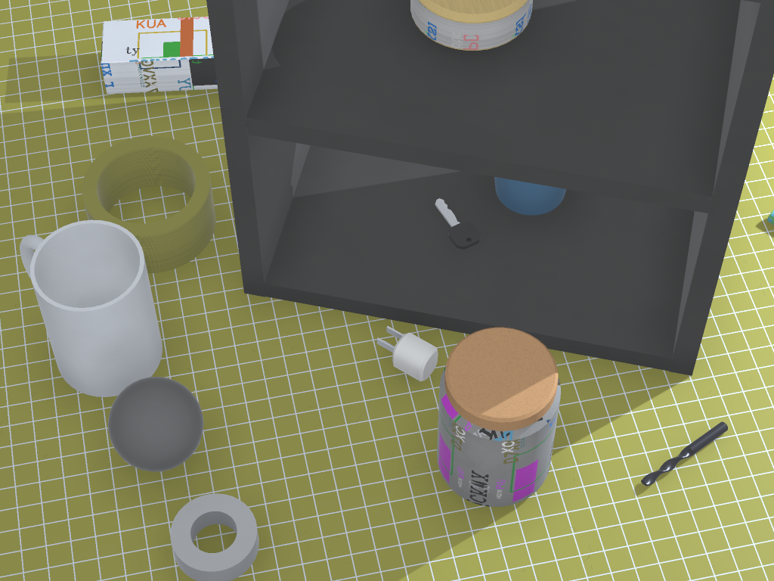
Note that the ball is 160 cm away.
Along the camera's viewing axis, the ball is 160 cm out.
